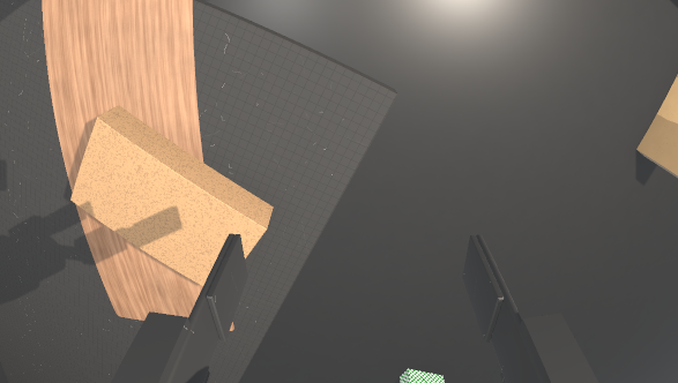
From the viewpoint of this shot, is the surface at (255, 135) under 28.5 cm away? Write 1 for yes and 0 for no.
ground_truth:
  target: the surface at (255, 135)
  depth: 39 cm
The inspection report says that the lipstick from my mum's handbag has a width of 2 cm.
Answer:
0
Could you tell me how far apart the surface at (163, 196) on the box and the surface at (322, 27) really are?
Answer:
approx. 79.5 cm
